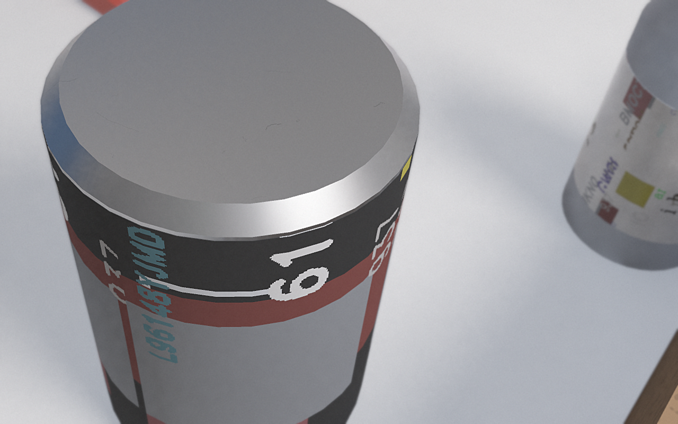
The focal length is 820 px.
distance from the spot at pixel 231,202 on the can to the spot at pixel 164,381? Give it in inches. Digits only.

2.4

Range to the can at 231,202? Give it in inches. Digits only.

5.4

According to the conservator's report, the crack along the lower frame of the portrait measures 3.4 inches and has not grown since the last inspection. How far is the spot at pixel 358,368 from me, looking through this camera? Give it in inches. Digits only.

8.1

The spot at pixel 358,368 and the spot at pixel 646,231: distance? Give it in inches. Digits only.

4.6

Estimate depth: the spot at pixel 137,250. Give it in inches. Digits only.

5.7

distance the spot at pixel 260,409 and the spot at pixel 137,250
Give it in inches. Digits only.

2.3

